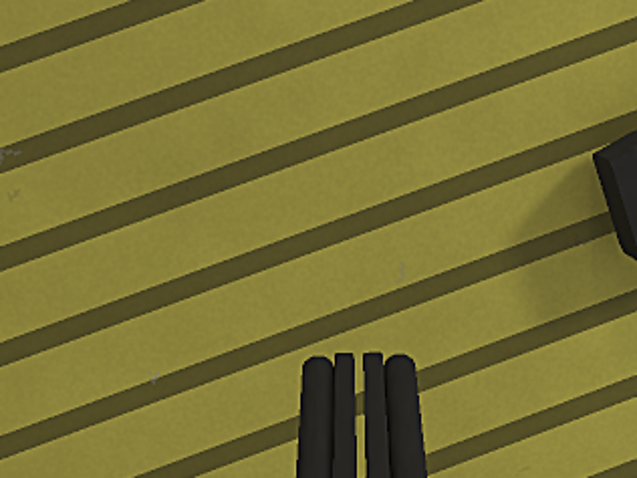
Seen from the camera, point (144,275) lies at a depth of 6.2 in.
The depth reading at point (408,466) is 4 in.
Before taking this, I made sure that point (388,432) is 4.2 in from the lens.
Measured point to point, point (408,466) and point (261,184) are 2.4 in apart.
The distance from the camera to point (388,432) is 4.2 in.
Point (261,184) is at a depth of 6.1 in.
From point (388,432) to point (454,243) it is 2.2 in.
